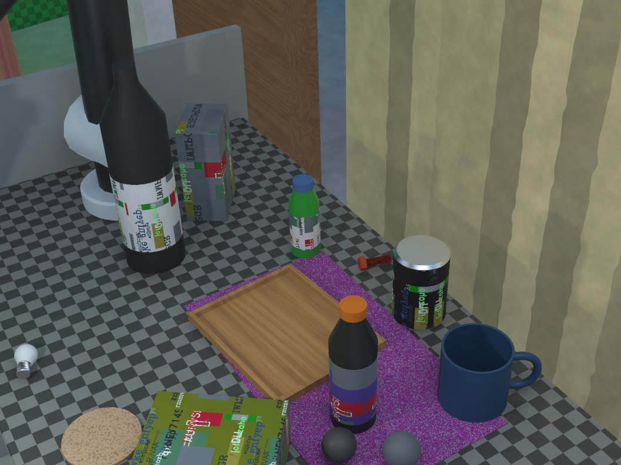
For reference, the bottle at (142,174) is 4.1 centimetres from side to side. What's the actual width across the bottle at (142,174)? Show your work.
Physical size = 4.1 cm (given)
No estimate is needed, so the answer is 4.1 cm.
